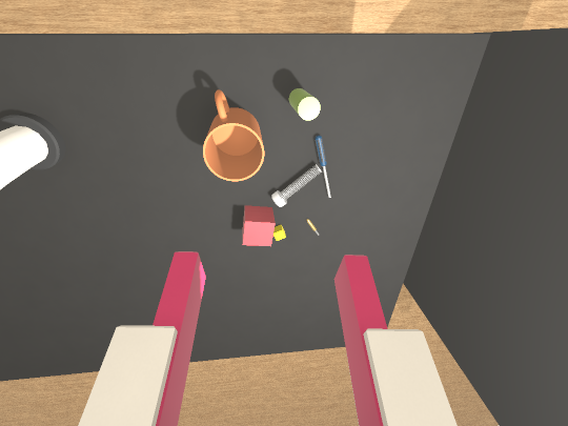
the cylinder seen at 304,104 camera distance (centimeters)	36.3
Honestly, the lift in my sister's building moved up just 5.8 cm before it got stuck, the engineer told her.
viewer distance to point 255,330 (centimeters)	76.4
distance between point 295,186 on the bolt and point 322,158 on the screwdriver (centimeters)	7.3
